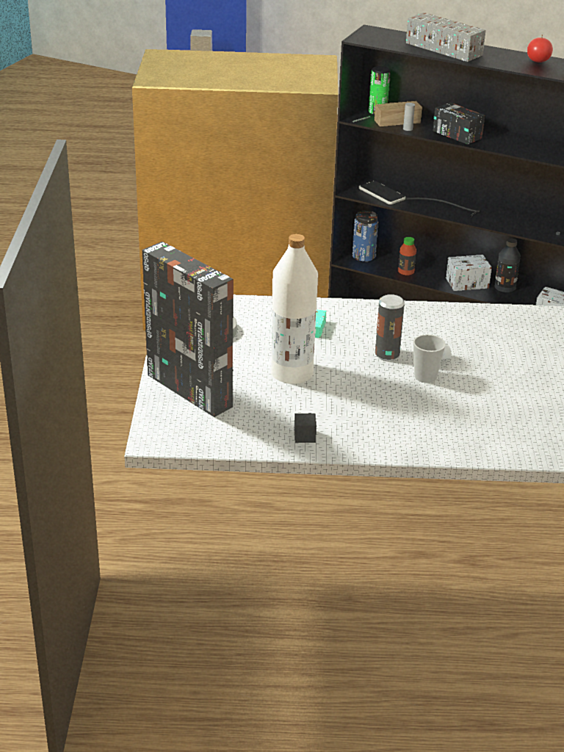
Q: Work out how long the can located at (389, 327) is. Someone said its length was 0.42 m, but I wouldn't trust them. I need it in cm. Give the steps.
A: Depth ≈ 256.2 cm
Endpoints: (386, 360), (392, 294)
Apparent size = sqrt((392 - 386)^2 + (360 - 294)^2) = 66 px
Focal length ≈ 1230 px
True size = depth * apparent size / focal length = 256.2 * 66 / 1230 = 13.7 cm
